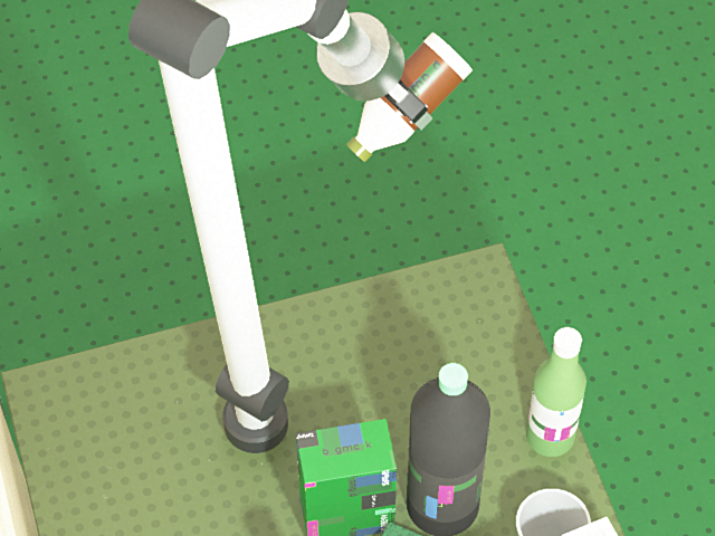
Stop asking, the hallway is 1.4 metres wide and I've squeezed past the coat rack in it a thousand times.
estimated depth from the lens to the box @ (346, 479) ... 2.08 metres
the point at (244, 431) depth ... 2.25 metres
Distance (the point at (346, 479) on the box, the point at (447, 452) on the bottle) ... 0.13 metres
